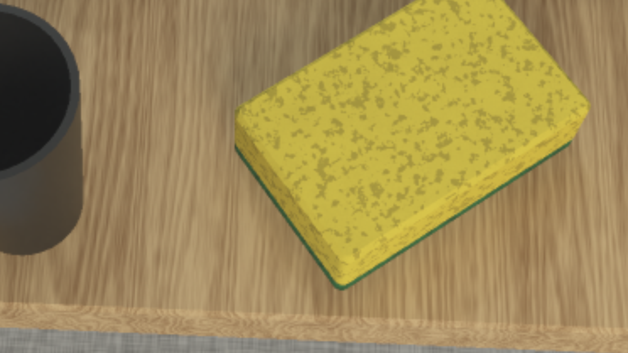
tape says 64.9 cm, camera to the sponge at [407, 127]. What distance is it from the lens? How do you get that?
Depth ≈ 64.9 cm (as stated)
No estimate is needed, so the answer is 64.9 cm.
